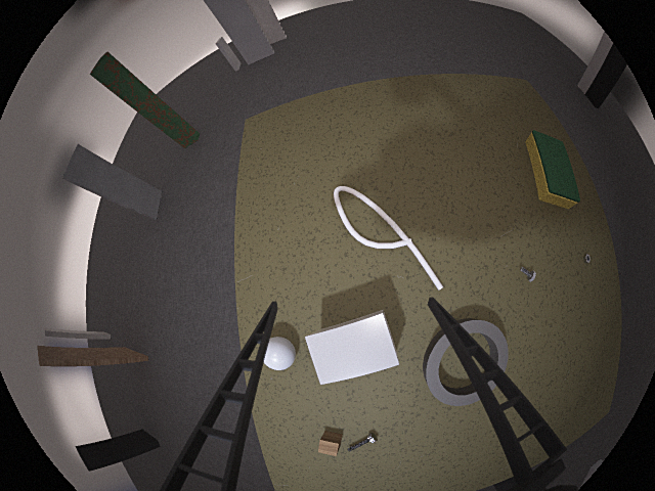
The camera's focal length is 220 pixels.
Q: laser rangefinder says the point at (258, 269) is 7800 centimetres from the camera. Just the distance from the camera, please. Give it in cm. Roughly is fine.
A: That 7800 centimetres doesn't fit this picture. I'd estimate 30 centimetres.
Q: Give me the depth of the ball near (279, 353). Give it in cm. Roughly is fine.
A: approximately 22 centimetres
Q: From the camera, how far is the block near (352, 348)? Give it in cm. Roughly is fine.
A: approximately 19 centimetres
